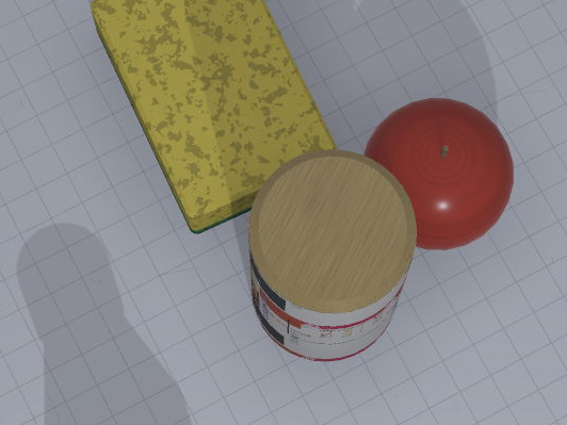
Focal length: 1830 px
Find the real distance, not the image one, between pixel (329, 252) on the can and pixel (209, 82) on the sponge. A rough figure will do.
14 centimeters
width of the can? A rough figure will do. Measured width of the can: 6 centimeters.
6 centimeters wide.
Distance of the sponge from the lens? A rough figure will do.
It's 78 centimeters away.
